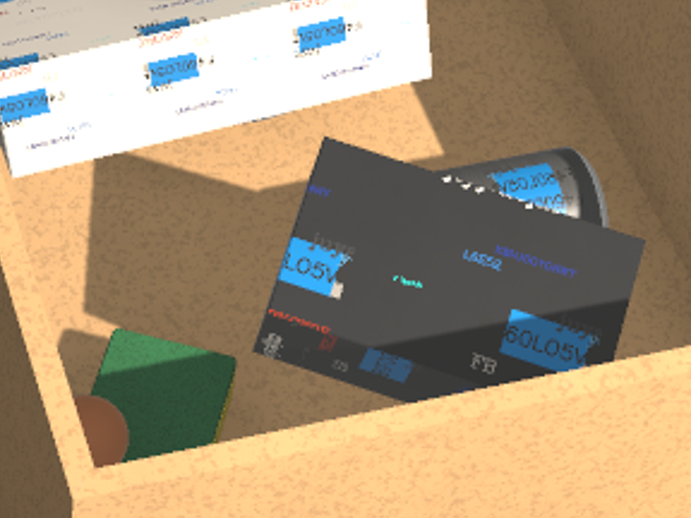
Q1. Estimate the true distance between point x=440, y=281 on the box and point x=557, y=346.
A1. Roughly 61 mm.

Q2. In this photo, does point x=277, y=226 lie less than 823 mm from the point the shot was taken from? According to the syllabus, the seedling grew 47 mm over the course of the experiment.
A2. Nope.

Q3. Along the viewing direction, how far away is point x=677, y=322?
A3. It's roughly 1199 mm from the lens.

